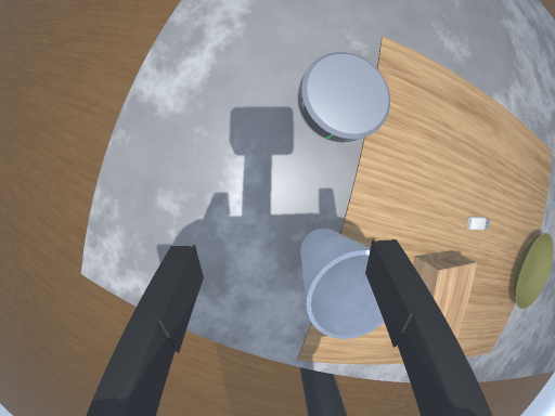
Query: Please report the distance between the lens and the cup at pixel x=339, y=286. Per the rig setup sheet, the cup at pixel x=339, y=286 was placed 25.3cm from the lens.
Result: 25.3cm
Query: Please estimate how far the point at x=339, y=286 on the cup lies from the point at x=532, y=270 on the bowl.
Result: 49.5cm
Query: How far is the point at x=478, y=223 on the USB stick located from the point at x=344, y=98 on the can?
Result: 28.2cm
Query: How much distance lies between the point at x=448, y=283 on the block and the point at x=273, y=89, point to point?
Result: 32cm
